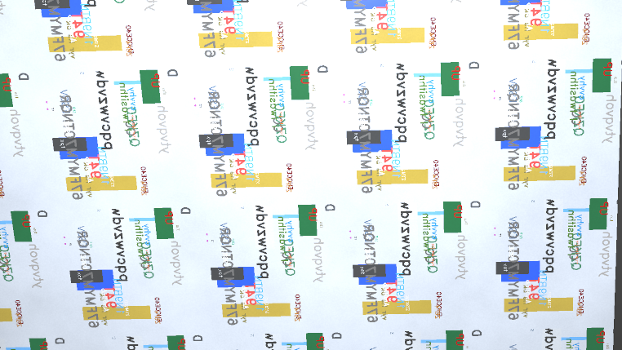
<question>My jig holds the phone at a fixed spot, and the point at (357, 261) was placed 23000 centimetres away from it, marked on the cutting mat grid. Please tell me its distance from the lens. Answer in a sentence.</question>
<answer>That 23000 centimetres doesn't fit this picture. I'd estimate 74.7 centimetres.</answer>
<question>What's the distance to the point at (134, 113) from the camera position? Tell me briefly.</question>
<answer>72.3 centimetres.</answer>
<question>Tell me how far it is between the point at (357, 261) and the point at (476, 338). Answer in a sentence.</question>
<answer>They're about 8.3 centimetres apart.</answer>
